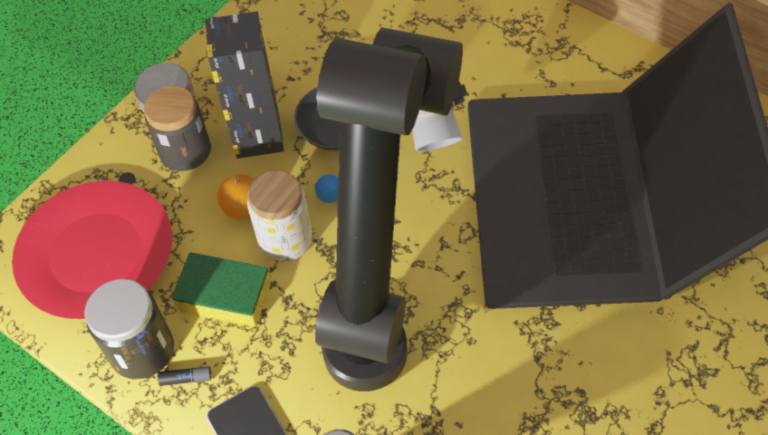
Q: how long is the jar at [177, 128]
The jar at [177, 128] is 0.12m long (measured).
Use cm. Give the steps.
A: Real size = 12.0 cm, as given
So the length is 12.0 cm.
